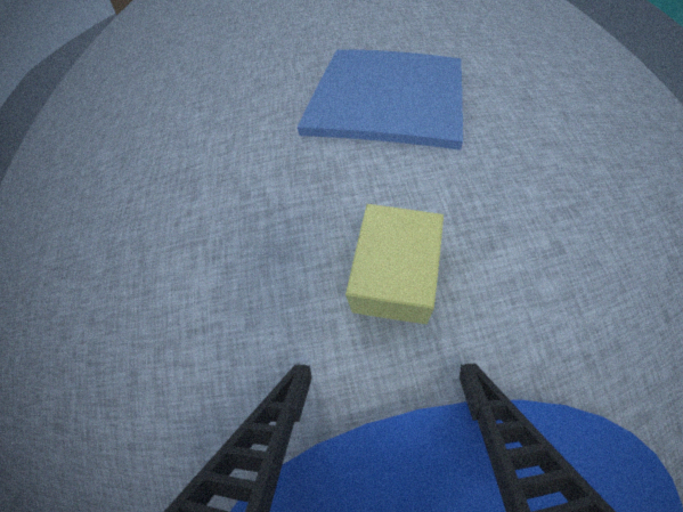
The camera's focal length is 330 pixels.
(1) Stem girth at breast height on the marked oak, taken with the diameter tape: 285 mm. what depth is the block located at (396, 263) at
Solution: 131 mm
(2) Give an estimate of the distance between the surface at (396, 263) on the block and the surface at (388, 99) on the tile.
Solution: 132 mm
